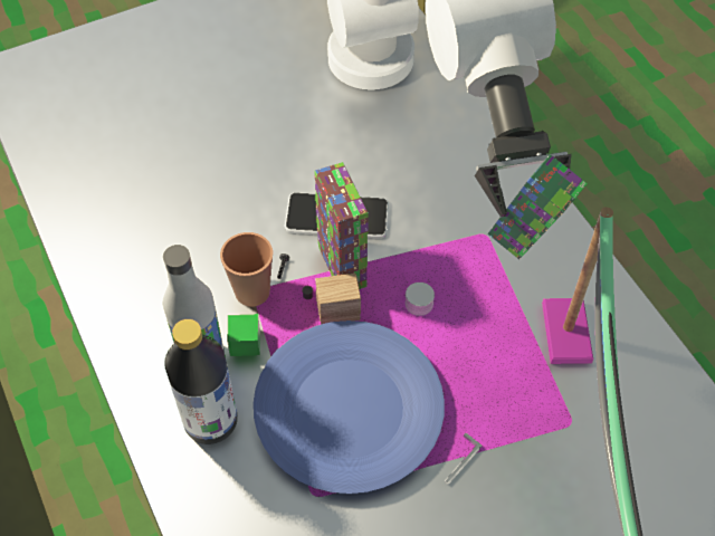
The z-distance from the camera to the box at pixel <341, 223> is 124.1 centimeters.
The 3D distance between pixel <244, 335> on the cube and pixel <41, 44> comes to 66.7 centimeters.
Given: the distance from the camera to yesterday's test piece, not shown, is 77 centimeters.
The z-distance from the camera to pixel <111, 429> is 207.4 centimeters.
